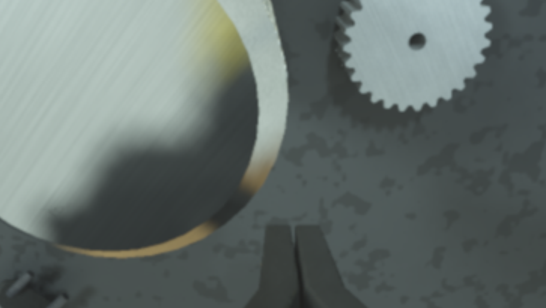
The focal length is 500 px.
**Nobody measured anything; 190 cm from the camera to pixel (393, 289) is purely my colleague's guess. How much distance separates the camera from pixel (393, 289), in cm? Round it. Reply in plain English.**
25 cm.

